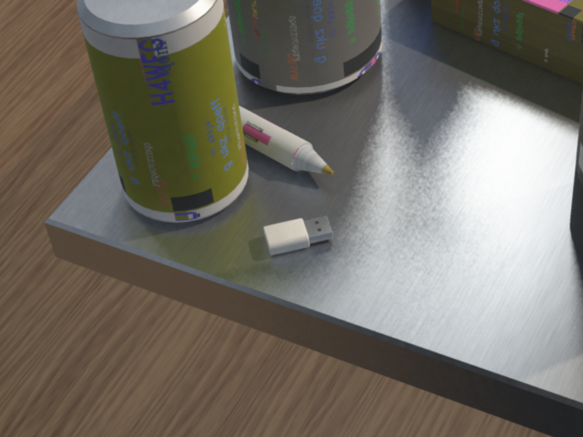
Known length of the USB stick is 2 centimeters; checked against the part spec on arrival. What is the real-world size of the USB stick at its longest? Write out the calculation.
Real size ~ 2.0 cm (from the question)
Answer: 2.0 cm
